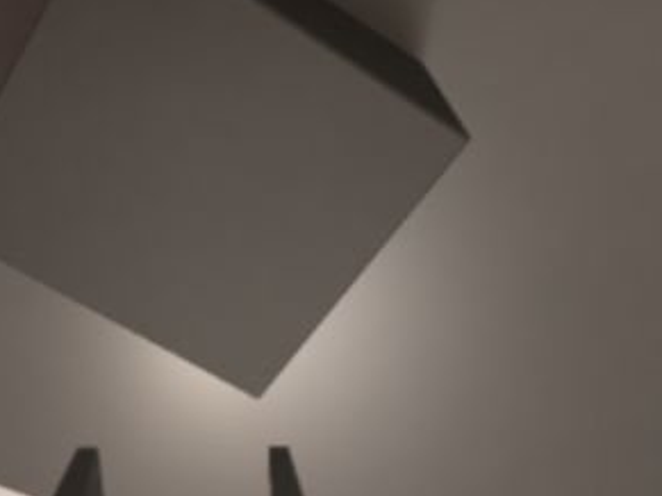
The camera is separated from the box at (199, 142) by 7.5 inches.
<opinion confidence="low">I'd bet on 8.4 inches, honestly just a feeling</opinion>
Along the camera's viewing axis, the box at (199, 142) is 7.5 inches out.
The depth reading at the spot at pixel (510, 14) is 9.6 inches.
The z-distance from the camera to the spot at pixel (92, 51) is 7 inches.
